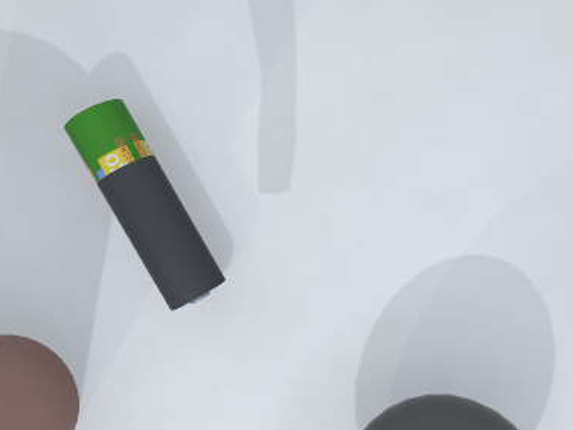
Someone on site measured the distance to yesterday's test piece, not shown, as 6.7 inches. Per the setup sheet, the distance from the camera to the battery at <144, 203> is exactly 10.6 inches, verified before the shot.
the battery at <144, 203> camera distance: 10.6 inches.
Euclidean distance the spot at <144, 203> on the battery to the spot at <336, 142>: 3.4 inches.
